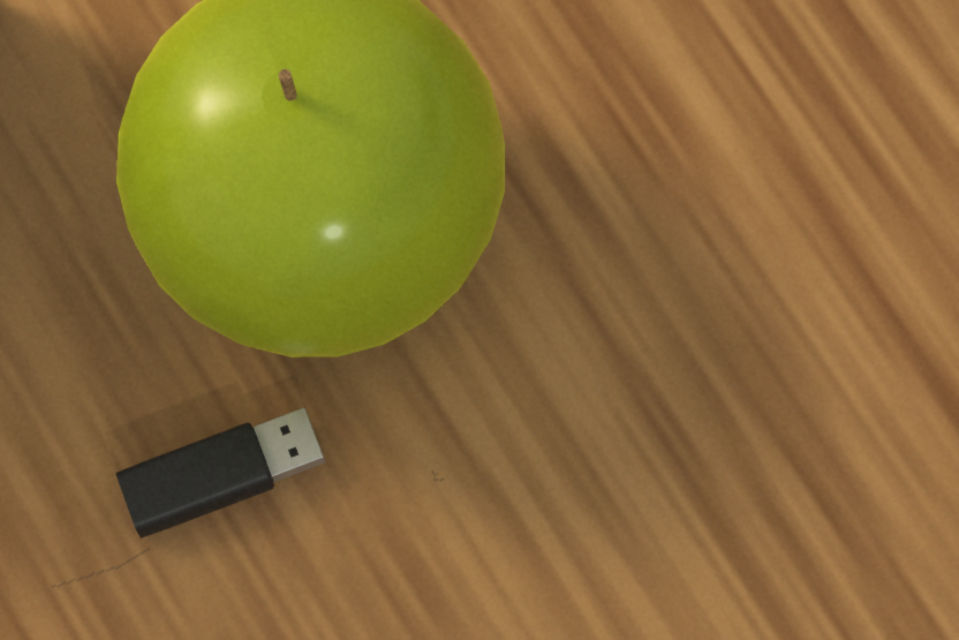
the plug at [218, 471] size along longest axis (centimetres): 4.3
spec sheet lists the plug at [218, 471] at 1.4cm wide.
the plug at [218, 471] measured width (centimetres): 1.4
